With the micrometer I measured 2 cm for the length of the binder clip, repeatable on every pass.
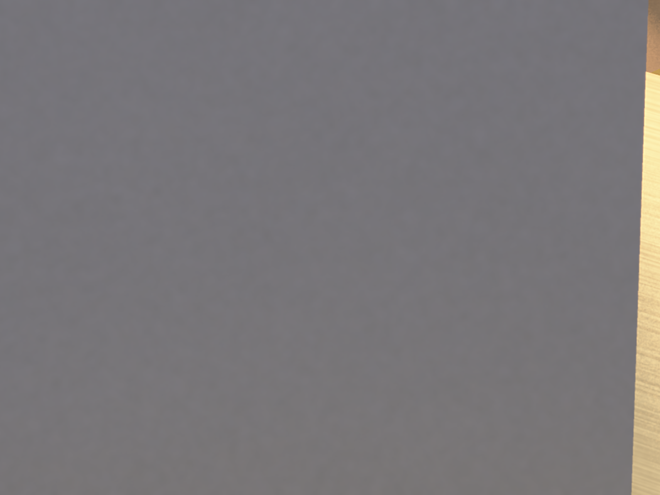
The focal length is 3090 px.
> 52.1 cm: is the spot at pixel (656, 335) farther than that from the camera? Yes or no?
Yes.
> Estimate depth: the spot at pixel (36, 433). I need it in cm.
Roughly 69.1 cm from the viewpoint.
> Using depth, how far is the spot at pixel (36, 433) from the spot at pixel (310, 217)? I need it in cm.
About 8.1 cm.
